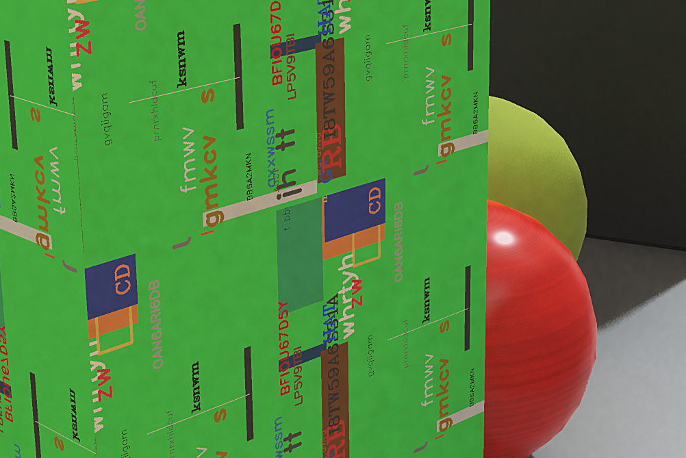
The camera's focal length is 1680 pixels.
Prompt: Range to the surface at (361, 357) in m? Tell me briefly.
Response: 0.292 m or so.

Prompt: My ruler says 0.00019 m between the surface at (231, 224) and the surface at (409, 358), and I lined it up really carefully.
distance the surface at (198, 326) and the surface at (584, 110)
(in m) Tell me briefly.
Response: Straight line: 0.287 m.

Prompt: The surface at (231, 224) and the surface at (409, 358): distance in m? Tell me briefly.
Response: That 0.00019 m doesn't fit this picture. I'd estimate 0.053 m.

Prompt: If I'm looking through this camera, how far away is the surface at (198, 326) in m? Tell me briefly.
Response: The depth is 0.264 m.

